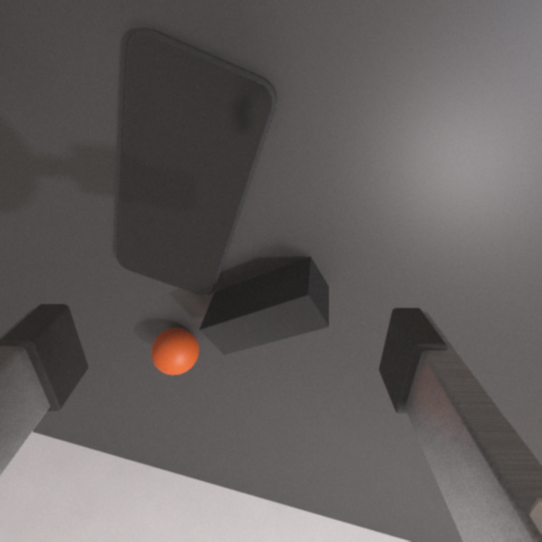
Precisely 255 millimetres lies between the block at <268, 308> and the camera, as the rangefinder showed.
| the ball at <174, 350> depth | 328 millimetres |
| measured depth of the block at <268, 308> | 255 millimetres |
